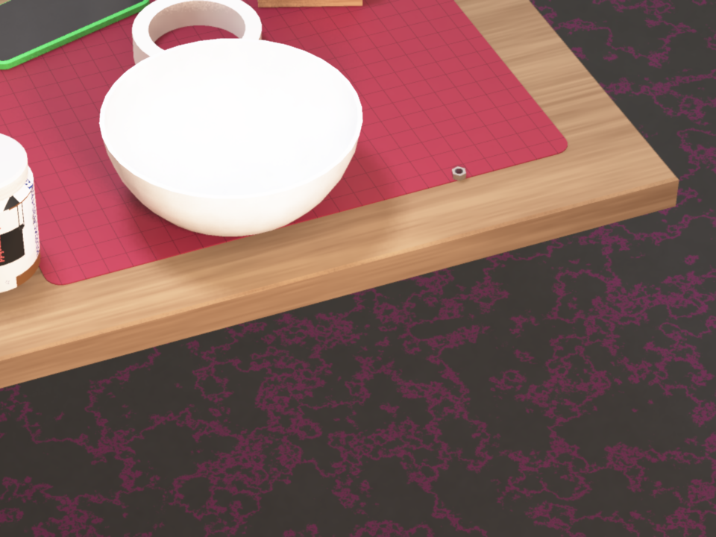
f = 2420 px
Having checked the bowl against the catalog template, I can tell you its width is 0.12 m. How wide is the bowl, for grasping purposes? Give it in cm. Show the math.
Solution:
Actual size ≈ 12.0 cm (from the question)
No estimate is needed, so the answer is 12.0 cm.
